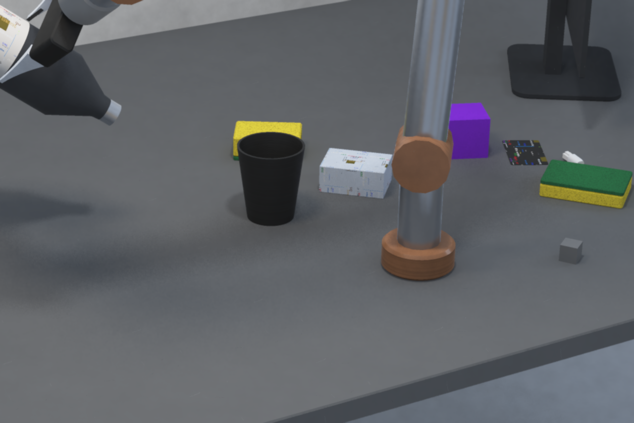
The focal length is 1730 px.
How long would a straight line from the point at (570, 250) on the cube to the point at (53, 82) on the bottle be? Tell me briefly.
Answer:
approx 68cm
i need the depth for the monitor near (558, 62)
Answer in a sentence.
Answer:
The camera is 274cm from the monitor near (558, 62).
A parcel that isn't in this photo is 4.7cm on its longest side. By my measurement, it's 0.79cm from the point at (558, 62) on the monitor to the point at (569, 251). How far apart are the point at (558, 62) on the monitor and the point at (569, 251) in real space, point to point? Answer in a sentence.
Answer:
0.79cm can't be right. It looks like about 63cm.
